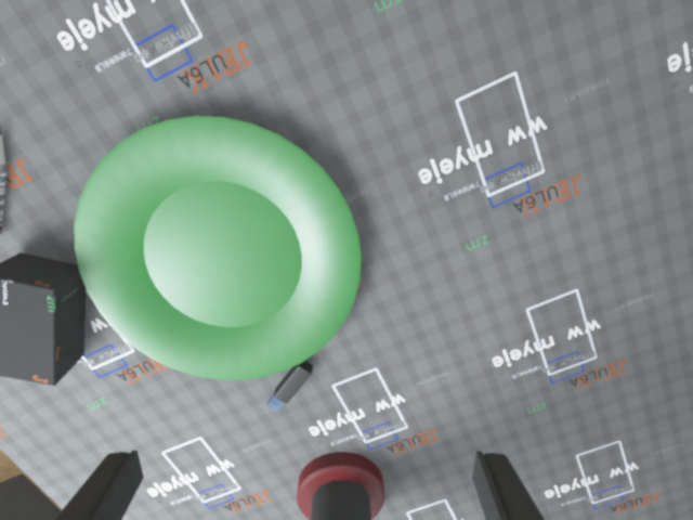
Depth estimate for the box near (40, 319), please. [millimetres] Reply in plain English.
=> The box near (40, 319) has a depth from the camera of 317 mm.
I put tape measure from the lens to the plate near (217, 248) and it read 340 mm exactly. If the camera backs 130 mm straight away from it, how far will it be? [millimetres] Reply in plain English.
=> That comes to 470 mm.
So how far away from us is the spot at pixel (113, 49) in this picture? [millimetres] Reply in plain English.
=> The range from the camera to the spot at pixel (113, 49) is 289 mm.
